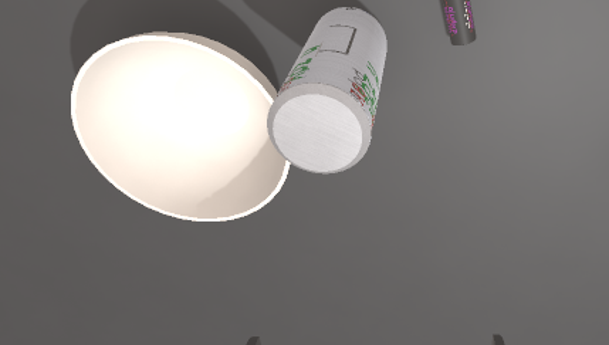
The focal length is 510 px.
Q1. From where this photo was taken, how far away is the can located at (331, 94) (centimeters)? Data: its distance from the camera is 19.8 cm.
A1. 19.8 centimeters

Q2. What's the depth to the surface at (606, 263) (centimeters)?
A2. 34.5 centimeters

